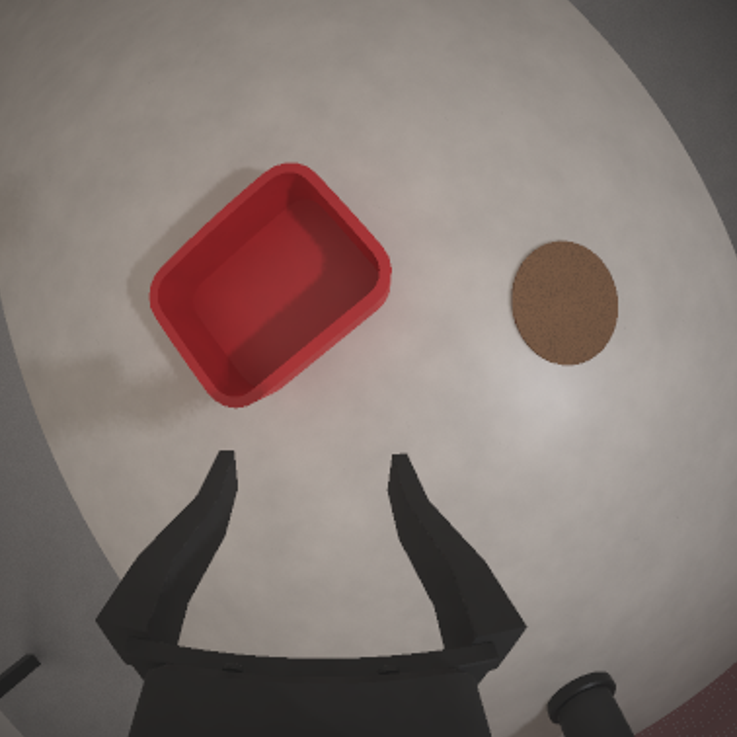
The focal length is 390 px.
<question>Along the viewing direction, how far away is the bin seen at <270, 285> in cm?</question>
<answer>30.6</answer>
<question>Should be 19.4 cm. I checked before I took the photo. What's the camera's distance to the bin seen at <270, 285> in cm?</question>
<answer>19.4</answer>
